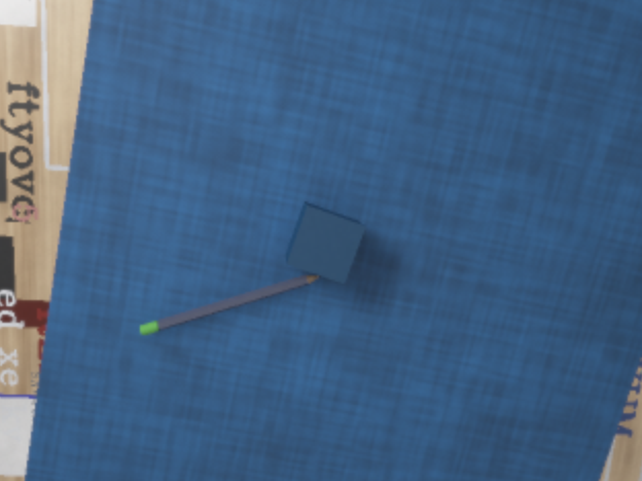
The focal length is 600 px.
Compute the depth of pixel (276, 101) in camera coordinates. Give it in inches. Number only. 15.9
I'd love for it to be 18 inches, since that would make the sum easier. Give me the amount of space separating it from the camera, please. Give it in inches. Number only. 15.9
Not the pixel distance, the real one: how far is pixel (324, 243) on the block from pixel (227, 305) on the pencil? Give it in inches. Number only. 3.4
